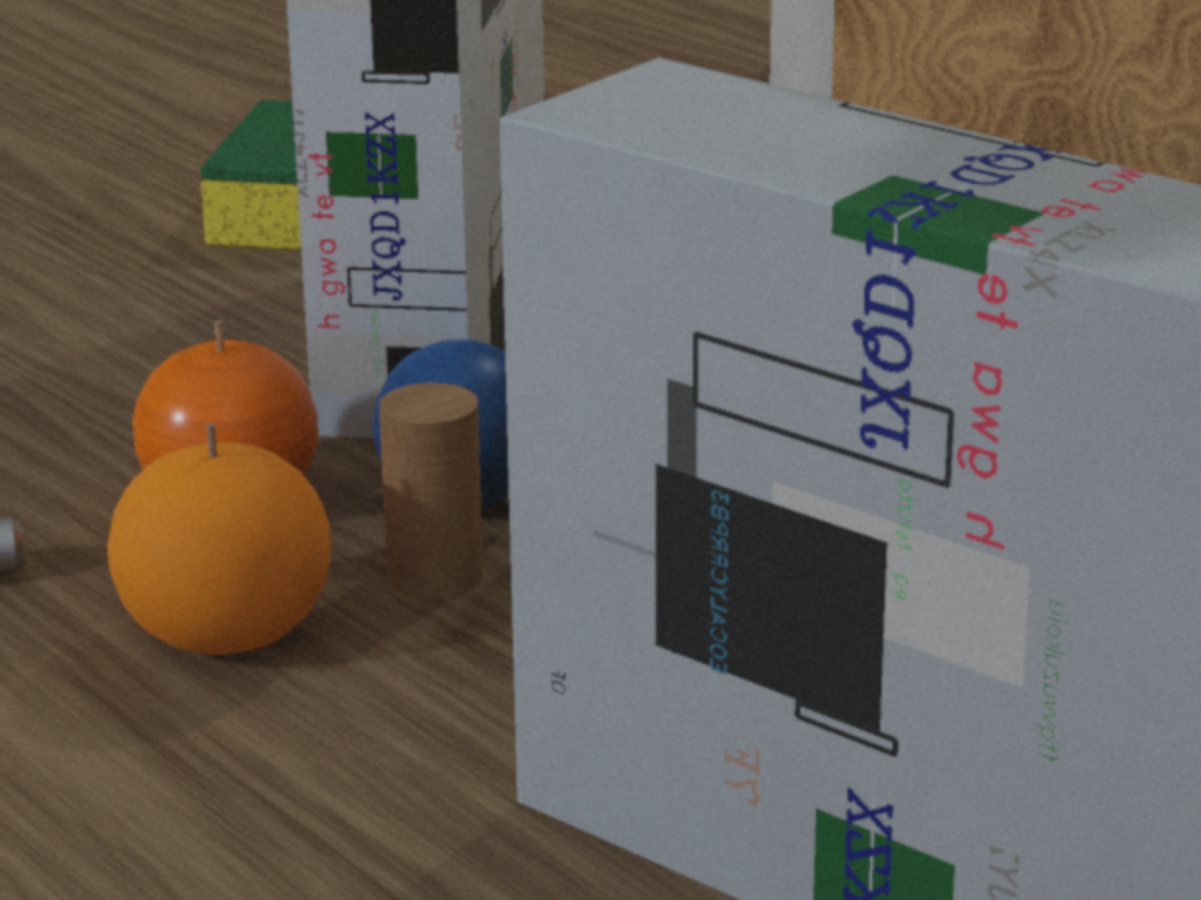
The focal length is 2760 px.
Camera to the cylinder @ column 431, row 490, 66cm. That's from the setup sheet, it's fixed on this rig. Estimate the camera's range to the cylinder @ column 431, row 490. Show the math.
Distance ≈ 66.0 cm (from the question)
There's nothing to calculate: the depth is 66.0 cm.
